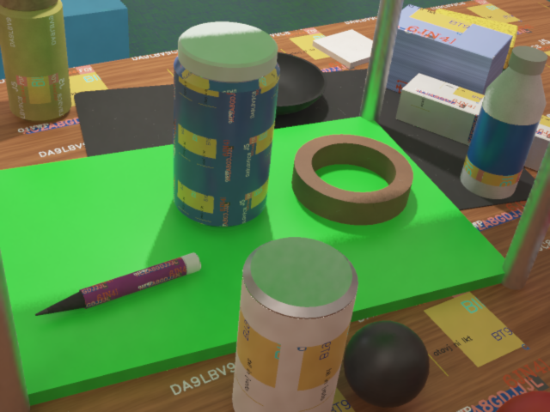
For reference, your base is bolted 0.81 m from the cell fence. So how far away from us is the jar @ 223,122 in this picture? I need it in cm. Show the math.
Physical size: about 16.2 cm
Opposite edges: (225, 227), (227, 22)
Size in pixels = sqrt((227 - 225)^2 + (227 - 22)^2) = 205 px
Focal length: about 730 px
Depth = focal length * physical size / size in pixels = 730 * 16.2 / 205 = 57.7 cm
